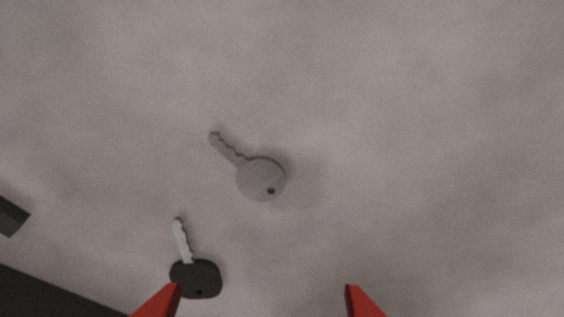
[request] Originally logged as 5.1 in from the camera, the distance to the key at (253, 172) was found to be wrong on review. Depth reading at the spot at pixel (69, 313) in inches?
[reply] 7.7
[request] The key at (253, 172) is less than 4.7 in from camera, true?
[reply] Nope
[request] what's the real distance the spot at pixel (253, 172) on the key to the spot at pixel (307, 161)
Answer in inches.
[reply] 1
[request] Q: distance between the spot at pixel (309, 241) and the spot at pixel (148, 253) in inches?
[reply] 3.5
